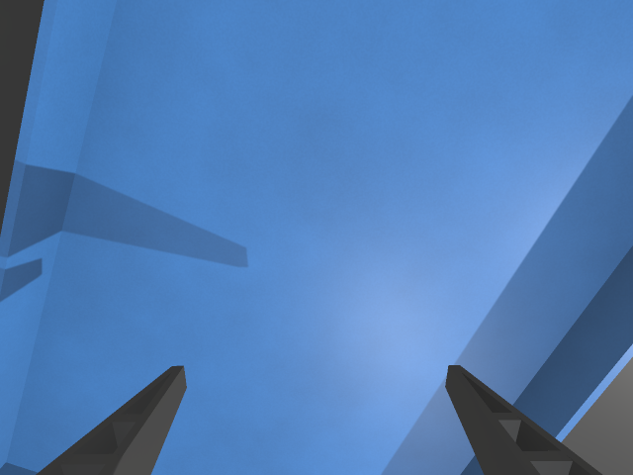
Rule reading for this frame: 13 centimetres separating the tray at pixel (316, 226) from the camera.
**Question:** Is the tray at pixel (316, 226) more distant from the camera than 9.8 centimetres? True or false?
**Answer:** True.

